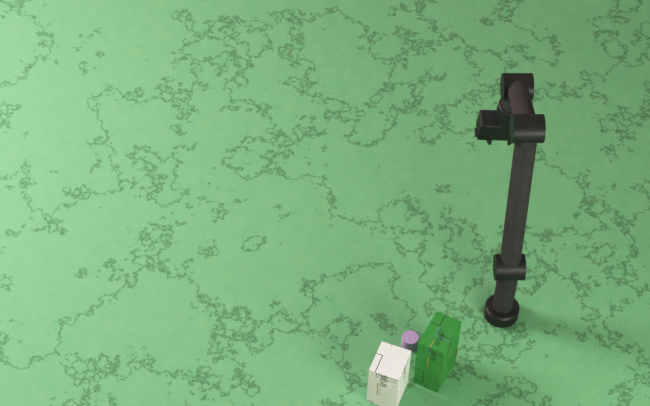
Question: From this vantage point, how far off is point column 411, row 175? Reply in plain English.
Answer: The depth is 3.98 meters.

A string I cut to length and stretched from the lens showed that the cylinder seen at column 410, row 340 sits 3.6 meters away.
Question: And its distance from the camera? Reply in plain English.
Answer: That's 3.6 meters.

